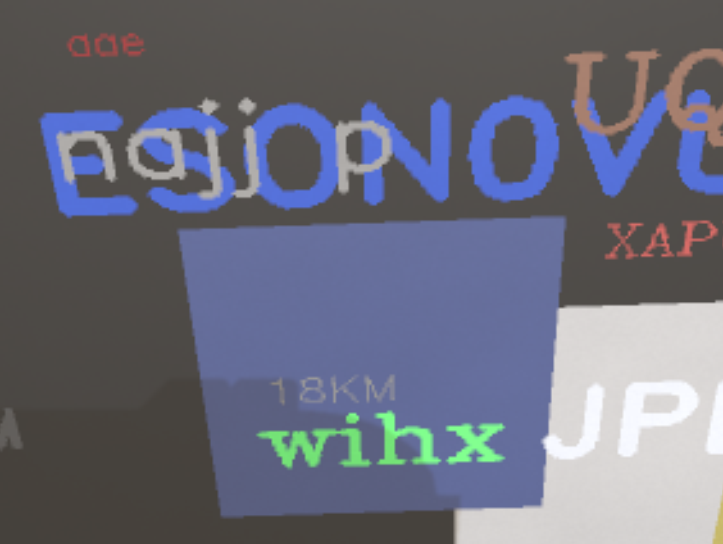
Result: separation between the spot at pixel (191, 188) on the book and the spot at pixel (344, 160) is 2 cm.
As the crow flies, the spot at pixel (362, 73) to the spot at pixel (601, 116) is 3 cm.
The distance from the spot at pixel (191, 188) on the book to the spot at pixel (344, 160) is 2 cm.
